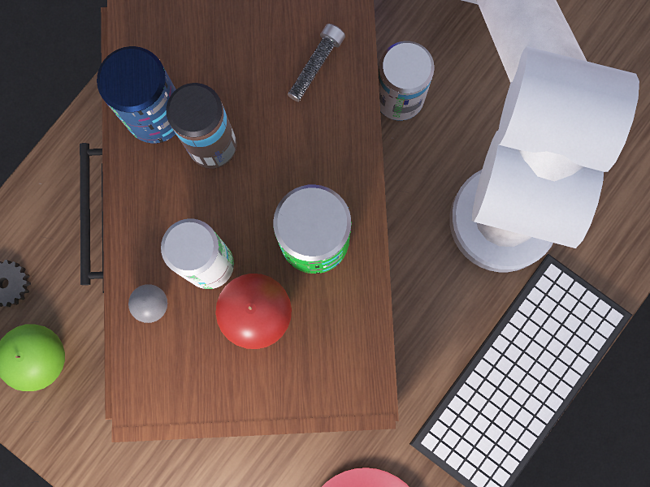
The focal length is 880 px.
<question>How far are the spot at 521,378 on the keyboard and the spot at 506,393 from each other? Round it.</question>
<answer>3 centimeters</answer>
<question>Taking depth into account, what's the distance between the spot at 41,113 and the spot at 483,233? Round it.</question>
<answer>128 centimeters</answer>
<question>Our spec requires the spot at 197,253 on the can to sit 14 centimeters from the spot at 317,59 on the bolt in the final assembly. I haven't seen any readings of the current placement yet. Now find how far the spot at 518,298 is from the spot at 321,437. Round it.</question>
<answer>31 centimeters</answer>
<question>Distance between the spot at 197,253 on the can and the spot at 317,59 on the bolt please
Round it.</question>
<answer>28 centimeters</answer>
